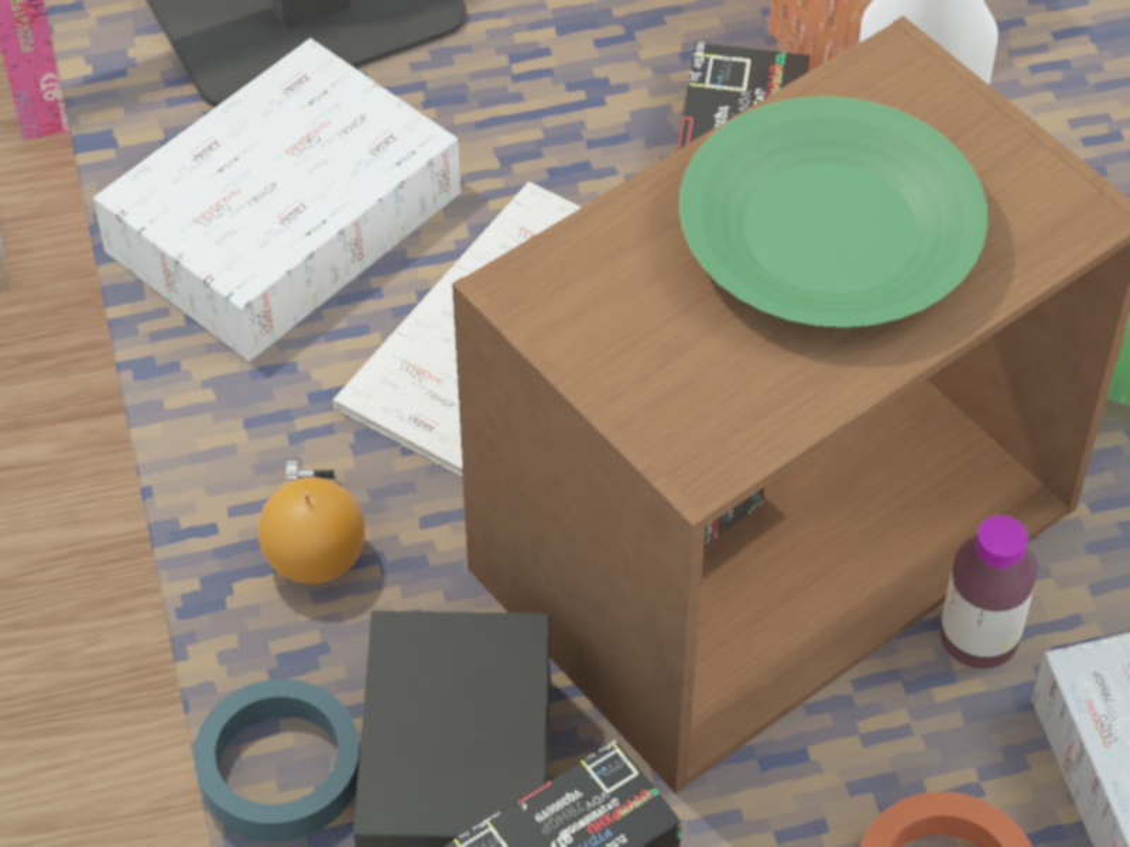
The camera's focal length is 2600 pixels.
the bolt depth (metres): 1.75
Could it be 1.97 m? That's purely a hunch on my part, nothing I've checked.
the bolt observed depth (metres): 1.75
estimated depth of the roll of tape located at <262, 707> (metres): 1.64
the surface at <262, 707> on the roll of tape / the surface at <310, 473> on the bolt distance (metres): 0.18
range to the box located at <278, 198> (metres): 1.83
